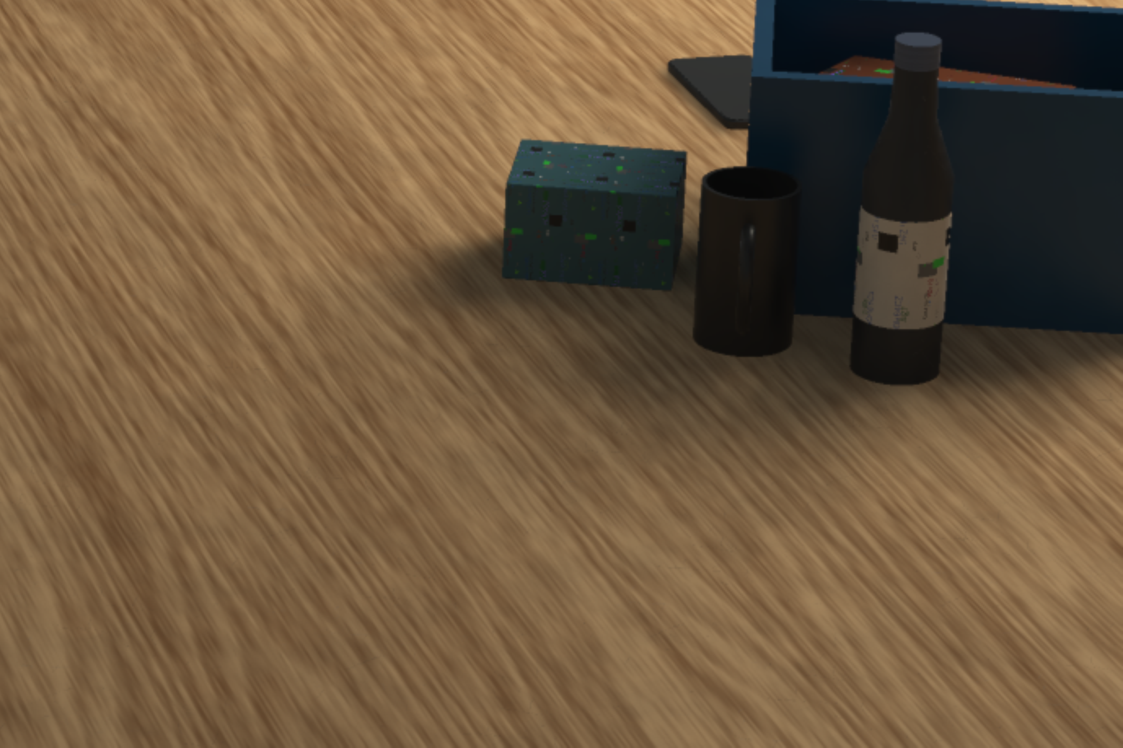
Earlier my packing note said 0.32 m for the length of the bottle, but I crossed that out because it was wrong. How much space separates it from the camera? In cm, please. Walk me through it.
Physical size: about 23.5 cm
Edge pixels: (893, 383), (919, 34)
Apparent size = sqrt((919 - 893)^2 + (383 - 34)^2) = 350 px
Focal length: about 4720 px
Distance = focal length * physical size / apparent size = 4720 * 23.5 / 350 = 316.9 cm
